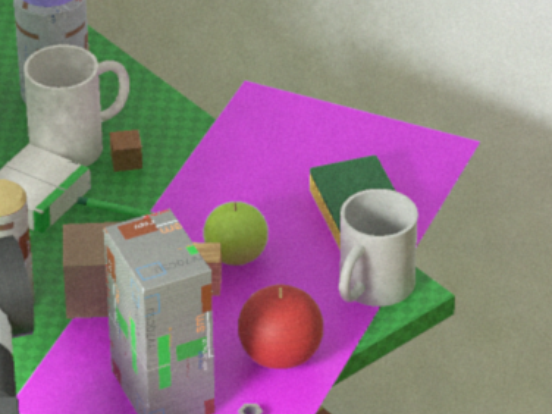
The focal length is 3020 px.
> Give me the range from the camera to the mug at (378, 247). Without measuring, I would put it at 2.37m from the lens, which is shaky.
Approximately 2.79m
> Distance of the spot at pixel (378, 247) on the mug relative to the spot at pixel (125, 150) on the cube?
Approximately 0.32m
